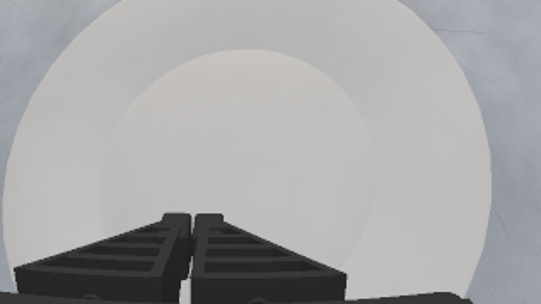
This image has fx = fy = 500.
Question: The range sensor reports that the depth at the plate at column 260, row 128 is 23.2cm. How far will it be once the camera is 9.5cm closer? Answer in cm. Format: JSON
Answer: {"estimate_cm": 13.7}

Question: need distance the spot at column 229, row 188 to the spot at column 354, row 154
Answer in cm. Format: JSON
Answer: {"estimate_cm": 5.8}

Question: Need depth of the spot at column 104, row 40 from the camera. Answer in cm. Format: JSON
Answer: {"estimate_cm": 25.2}

